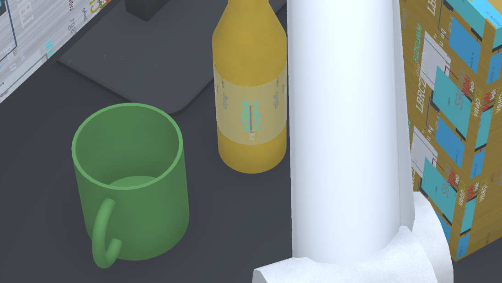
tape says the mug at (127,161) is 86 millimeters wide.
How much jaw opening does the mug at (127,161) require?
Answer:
You said it's 86 millimeters.
